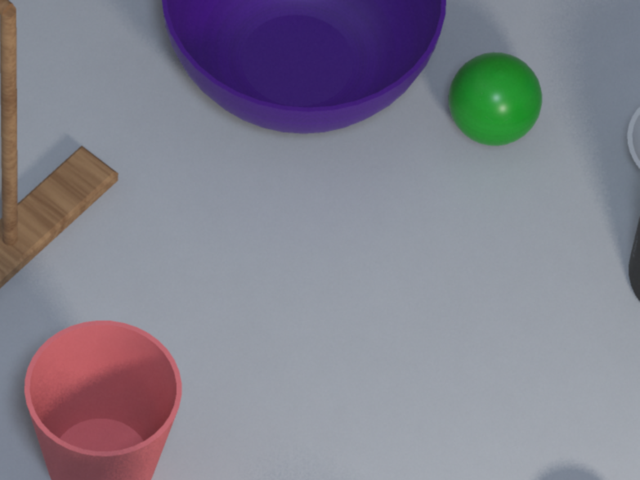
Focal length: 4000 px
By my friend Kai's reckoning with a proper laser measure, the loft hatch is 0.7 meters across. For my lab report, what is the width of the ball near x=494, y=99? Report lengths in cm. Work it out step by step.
Depth ≈ 240.9 cm
Opposite edges: (449, 99), (541, 99)
Apparent size = 541 - 449 = 92 px
Physical size = depth · apparent size / focal length = 240.9 · 92 / 4000 = 5.5 cm
